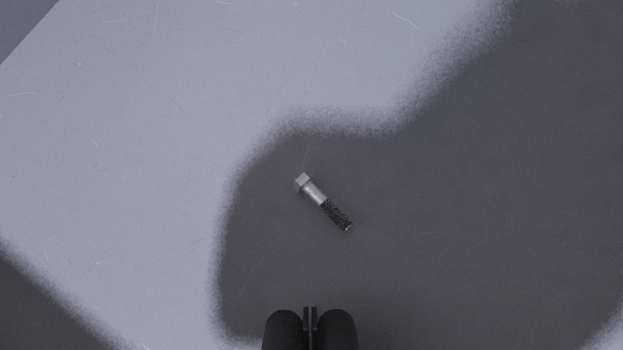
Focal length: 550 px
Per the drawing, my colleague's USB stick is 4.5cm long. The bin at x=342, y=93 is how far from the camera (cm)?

17.3

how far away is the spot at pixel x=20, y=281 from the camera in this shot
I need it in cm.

16.6

